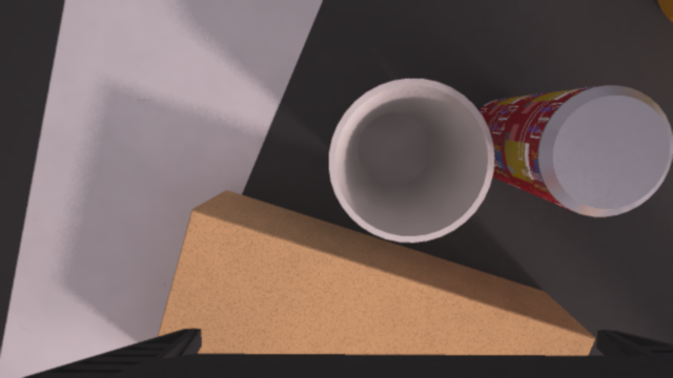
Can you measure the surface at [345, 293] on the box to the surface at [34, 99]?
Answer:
About 43 inches.
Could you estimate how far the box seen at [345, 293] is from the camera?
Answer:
About 10.2 inches.
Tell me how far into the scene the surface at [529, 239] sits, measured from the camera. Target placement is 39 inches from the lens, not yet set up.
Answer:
About 12.7 inches.
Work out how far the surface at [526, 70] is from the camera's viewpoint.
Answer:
About 12.1 inches.
